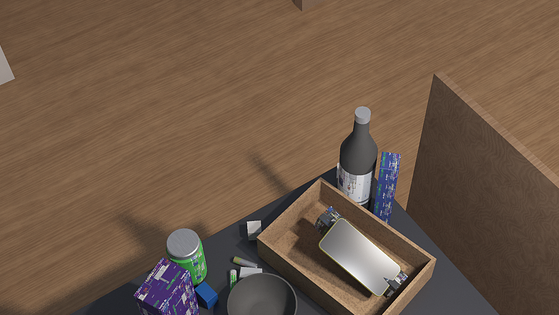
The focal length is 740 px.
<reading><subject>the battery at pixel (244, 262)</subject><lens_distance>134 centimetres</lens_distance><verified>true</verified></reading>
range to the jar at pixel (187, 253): 125 centimetres.
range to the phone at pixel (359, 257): 127 centimetres.
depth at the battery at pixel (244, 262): 134 centimetres.
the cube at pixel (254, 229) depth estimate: 137 centimetres.
